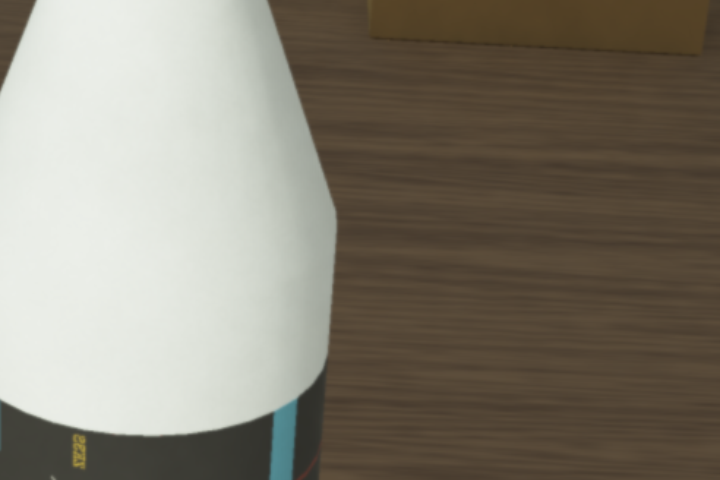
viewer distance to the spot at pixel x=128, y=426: 14.4 inches.
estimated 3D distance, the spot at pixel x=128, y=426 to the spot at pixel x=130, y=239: 1.2 inches.
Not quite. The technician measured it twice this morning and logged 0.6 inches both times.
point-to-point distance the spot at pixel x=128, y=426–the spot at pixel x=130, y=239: 0.6 inches.
